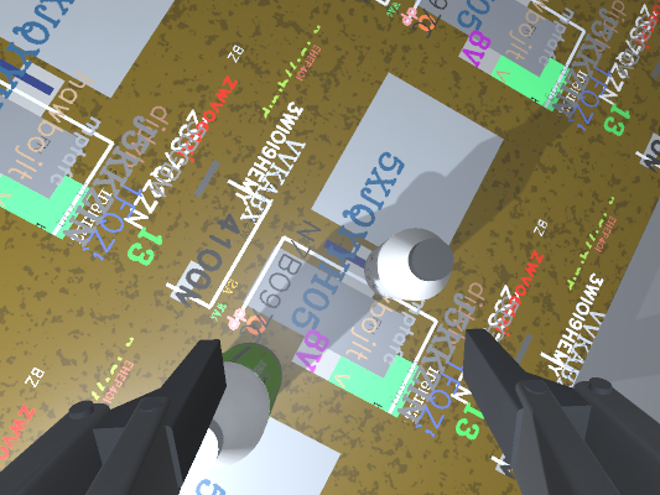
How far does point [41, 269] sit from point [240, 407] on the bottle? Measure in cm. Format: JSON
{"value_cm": 29.1}
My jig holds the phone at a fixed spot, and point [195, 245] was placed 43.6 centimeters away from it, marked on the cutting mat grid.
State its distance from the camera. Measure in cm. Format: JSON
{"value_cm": 43.6}
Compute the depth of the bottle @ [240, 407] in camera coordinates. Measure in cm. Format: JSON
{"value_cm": 26.7}
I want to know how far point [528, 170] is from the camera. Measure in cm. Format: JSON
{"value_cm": 45.9}
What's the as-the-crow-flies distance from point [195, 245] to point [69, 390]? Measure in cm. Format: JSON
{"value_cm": 19}
